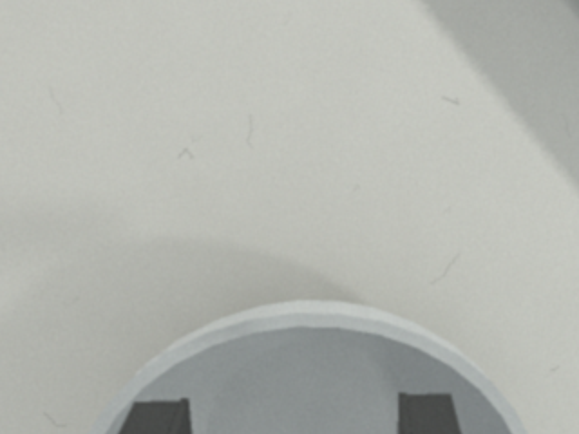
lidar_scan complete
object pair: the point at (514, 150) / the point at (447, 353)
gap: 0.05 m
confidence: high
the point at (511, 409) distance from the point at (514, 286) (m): 0.04
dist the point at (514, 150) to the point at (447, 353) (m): 0.05
